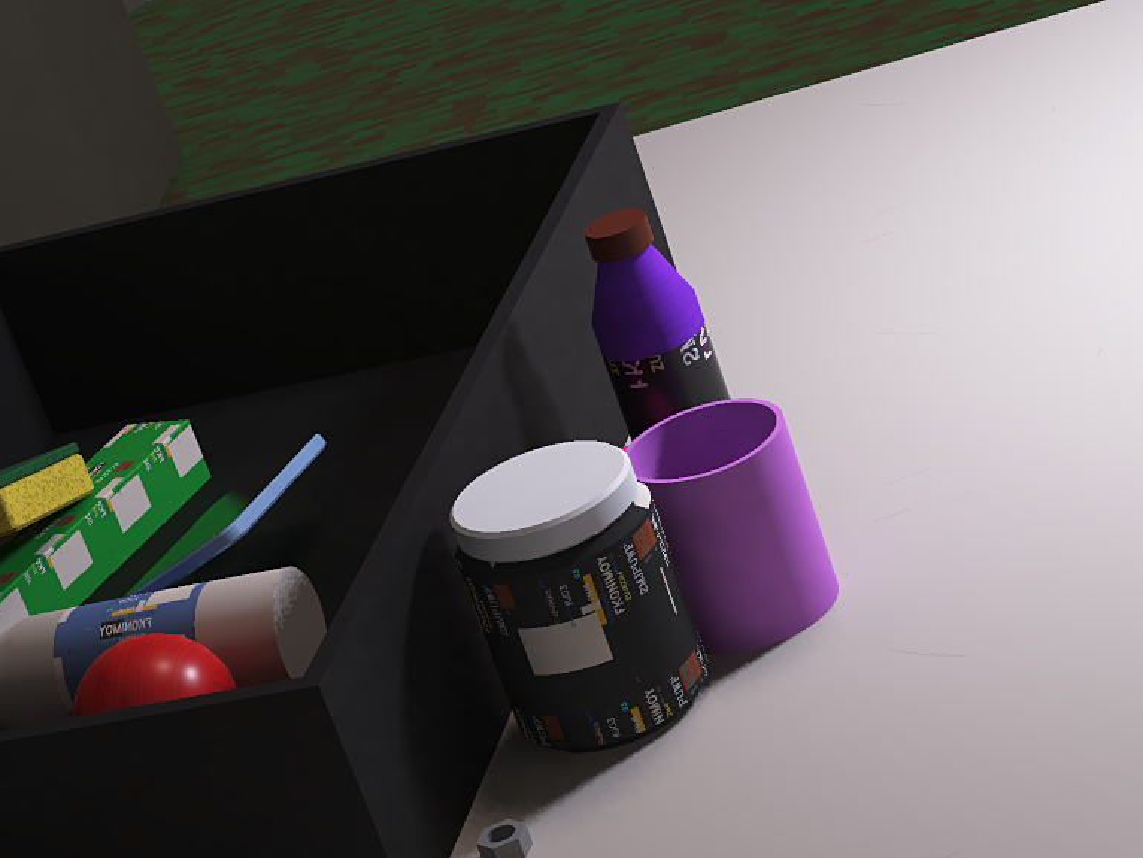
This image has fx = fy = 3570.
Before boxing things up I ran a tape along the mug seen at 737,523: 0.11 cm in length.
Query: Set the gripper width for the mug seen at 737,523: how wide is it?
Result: 0.07 m
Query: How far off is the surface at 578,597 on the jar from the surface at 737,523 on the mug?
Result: 0.09 m
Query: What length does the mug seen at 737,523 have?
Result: 0.11 cm can't be right. It looks like about 0.11 m.
